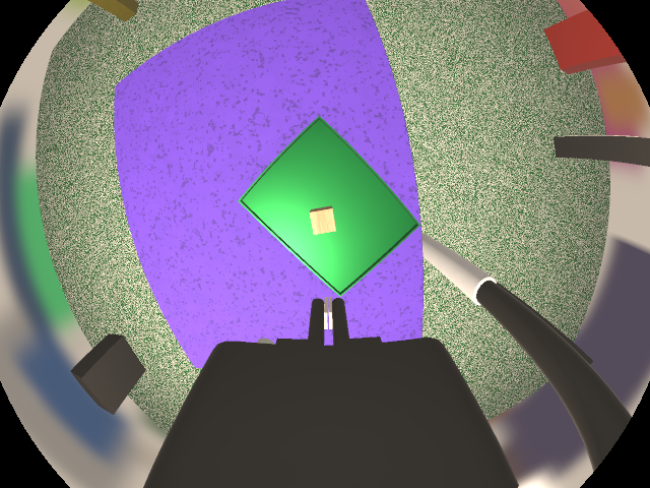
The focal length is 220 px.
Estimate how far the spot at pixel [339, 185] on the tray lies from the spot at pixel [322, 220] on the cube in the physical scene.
approx. 8.4 cm
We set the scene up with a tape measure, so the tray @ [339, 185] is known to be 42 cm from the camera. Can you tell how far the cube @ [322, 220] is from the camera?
approx. 39.7 cm
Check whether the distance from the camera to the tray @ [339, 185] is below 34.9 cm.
no
